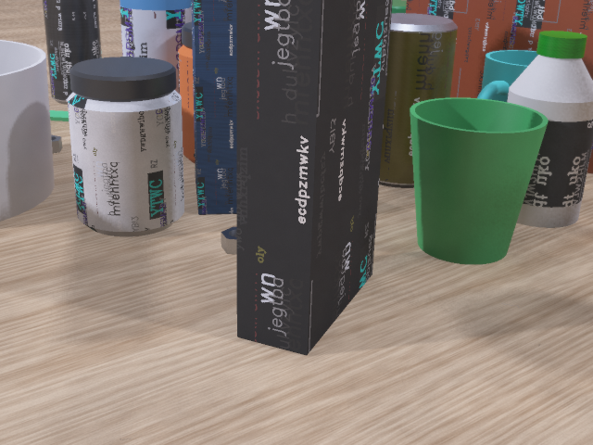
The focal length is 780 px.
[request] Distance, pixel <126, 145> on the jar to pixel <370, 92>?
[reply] 16.1 cm.
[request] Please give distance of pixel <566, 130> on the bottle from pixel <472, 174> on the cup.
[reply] 10.2 cm.
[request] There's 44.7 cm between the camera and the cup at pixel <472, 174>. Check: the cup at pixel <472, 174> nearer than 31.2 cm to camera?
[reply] No.
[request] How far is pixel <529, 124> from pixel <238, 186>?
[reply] 21.4 cm.
